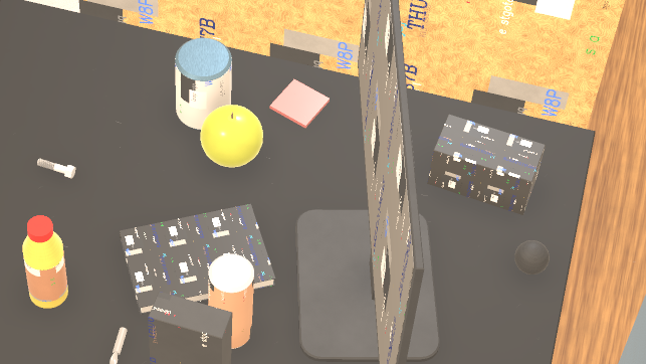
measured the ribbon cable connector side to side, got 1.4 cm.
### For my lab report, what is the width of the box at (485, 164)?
~13 cm

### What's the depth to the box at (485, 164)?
~204 cm

